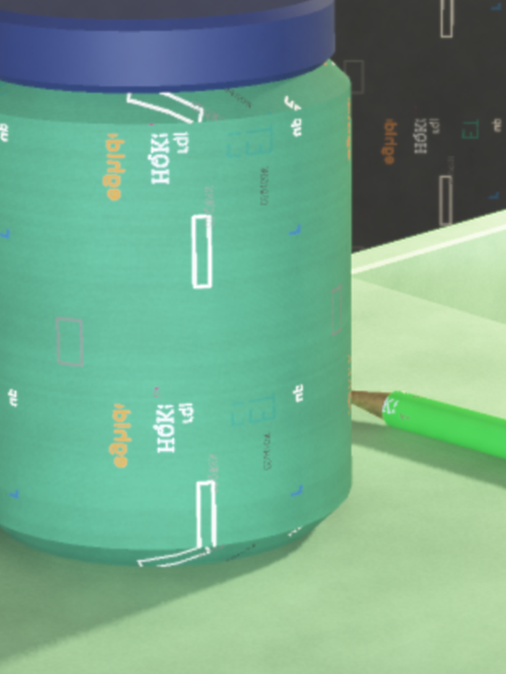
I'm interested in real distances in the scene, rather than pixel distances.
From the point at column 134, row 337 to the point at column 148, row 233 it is 2 centimetres.
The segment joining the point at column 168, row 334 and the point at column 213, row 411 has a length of 2 centimetres.
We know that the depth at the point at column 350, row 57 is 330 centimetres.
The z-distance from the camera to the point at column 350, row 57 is 330 centimetres.
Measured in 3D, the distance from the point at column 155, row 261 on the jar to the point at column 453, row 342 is 22 centimetres.
